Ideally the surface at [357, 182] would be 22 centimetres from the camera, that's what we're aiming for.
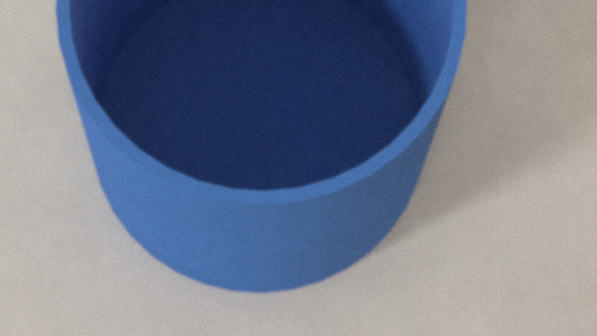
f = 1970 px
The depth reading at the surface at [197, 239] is 46 centimetres.
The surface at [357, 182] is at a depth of 42 centimetres.
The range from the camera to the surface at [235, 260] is 48 centimetres.
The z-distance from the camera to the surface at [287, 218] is 43 centimetres.
